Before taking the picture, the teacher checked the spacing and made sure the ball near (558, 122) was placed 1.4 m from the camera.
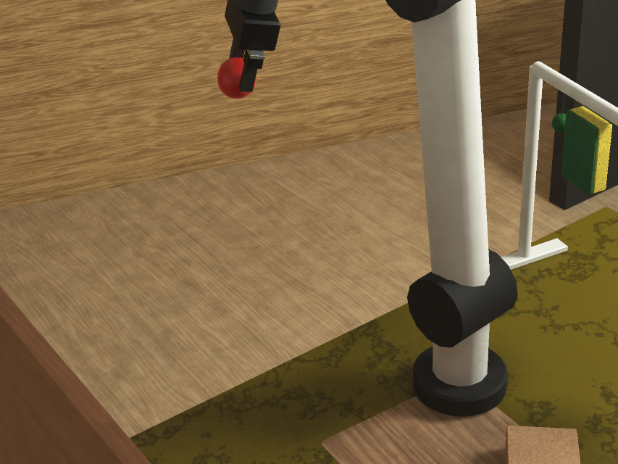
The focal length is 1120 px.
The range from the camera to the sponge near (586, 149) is 1.3 m.
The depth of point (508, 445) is 1.2 m.
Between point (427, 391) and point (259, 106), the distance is 1.9 m.
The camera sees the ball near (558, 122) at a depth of 1.4 m.
